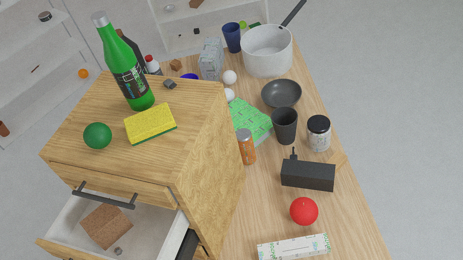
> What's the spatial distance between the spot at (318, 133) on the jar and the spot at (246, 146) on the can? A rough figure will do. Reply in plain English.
~22 centimeters
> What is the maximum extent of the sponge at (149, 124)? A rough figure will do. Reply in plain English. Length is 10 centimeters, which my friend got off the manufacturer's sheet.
10 centimeters end to end.
